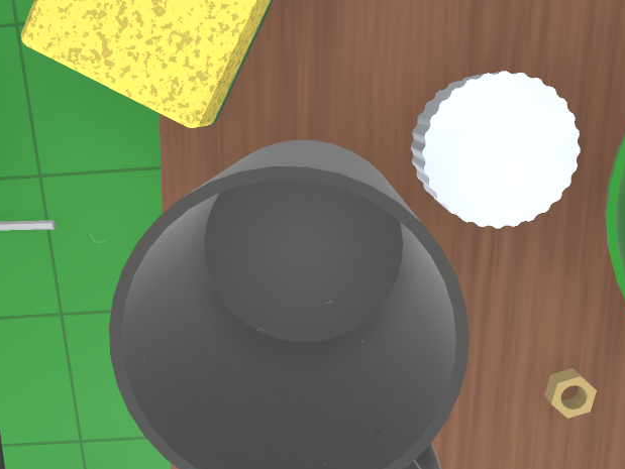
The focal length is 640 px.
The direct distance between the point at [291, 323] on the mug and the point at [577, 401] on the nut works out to 12.1 cm.
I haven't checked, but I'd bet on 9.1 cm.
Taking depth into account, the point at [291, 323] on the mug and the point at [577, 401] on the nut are 12.1 cm apart.
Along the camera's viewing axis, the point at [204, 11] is 20.1 cm out.
